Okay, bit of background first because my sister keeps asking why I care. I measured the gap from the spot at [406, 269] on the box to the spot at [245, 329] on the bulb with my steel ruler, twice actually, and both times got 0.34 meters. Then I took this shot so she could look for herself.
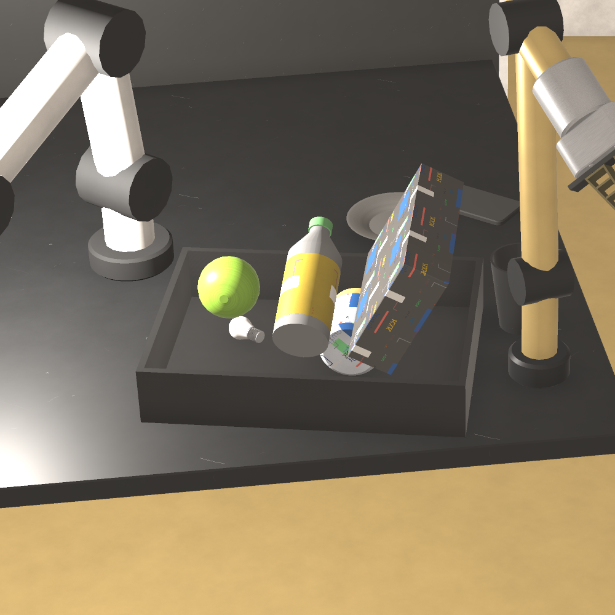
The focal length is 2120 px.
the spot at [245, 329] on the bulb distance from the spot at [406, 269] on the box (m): 0.34
